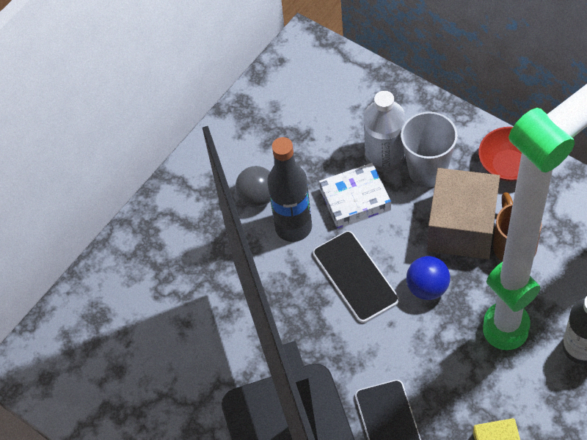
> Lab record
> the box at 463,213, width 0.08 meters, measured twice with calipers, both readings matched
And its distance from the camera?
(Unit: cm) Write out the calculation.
True size ≈ 8.0 cm, as given
Edge pixels: (431, 209), (494, 217)
Size in the image = √((494 - 431)² + (217 - 209)²) = 64 px
Focal length ≈ 1280 px
Depth = focal length · true size / size in the image = 1280 · 8.0 / 64 = 160.0 cm
